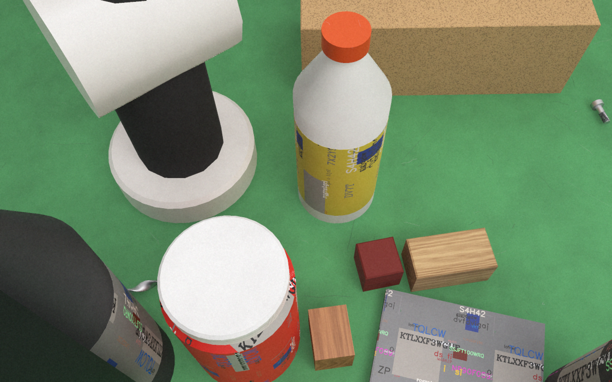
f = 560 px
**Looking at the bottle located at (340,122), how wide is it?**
Somewhere near 65 mm.

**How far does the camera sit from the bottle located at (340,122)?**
Looks like 365 mm.

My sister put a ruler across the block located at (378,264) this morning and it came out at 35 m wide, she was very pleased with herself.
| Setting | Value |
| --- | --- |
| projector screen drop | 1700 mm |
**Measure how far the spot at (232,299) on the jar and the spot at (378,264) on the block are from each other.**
About 158 mm, straight-line.

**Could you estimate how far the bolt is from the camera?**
About 534 mm from the camera.

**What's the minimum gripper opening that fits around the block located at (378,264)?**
It looks closer to 35 mm, so I'd double-check that 35 m.

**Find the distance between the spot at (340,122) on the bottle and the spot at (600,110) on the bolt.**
Somewhere around 310 mm.

